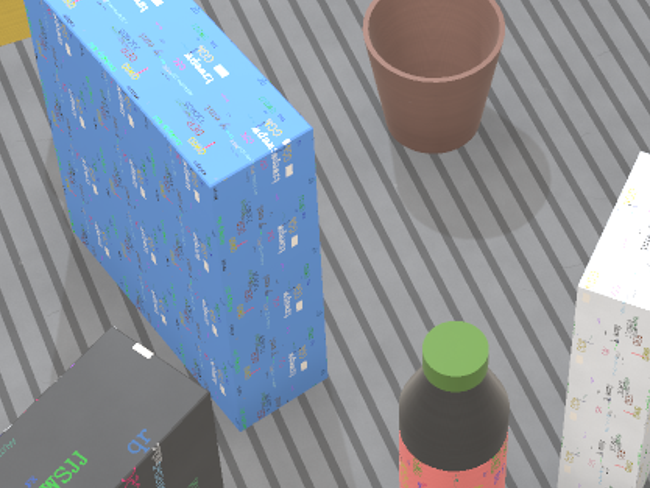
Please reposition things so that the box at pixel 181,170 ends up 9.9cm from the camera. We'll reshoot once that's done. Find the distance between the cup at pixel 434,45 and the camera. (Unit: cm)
129.6cm
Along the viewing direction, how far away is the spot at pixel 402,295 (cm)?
123cm
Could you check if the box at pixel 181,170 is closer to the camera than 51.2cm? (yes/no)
No
